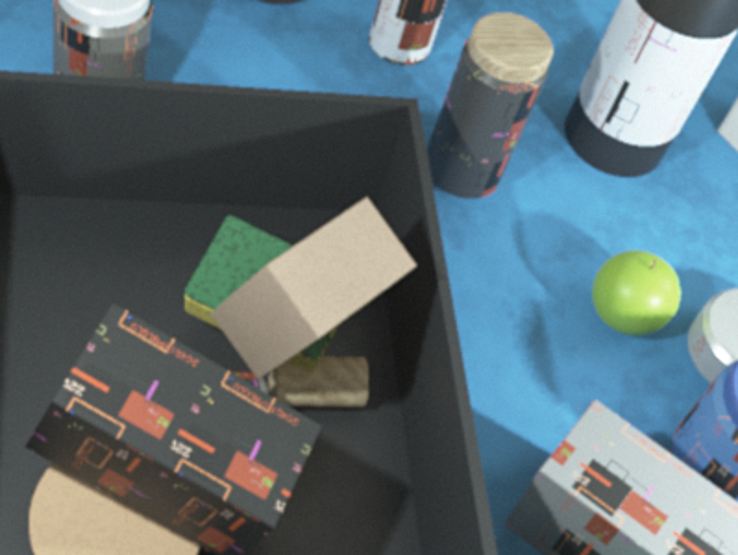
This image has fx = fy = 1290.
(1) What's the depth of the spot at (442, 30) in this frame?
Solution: 113.3 cm
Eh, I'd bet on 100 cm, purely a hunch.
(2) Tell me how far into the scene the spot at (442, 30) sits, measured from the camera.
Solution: 113.3 cm
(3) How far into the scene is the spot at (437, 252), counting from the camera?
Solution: 82.4 cm
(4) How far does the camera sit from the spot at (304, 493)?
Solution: 83.4 cm
